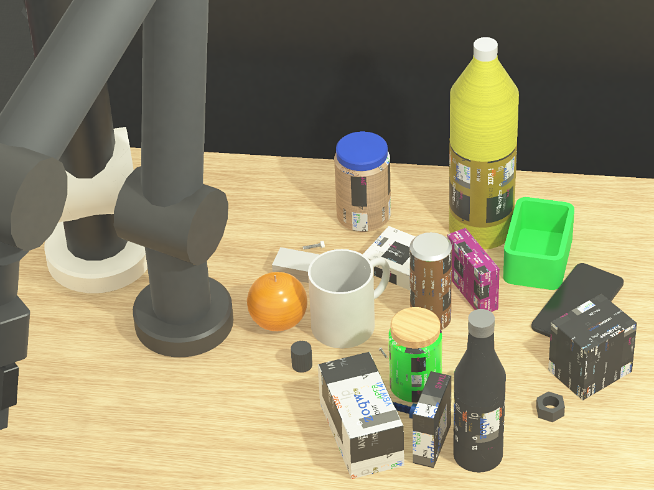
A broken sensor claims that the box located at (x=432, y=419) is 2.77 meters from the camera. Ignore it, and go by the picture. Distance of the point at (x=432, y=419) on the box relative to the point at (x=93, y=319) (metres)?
They're about 0.52 meters apart.
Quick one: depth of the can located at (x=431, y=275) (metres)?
2.45 meters from the camera.
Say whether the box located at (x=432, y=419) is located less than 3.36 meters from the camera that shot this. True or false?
True.
